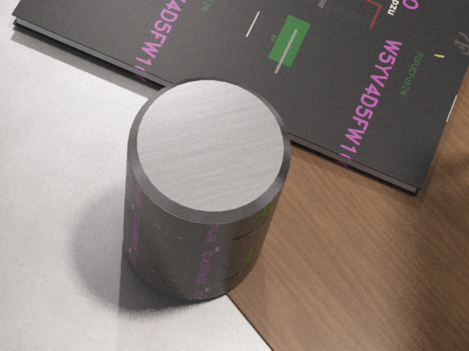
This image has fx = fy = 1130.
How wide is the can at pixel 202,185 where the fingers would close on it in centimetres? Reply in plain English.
That'd be about 7.2 cm.
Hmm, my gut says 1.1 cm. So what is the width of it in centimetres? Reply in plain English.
Probably around 7.2 cm.
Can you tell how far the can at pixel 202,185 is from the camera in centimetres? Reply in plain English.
Maybe 50 cm.
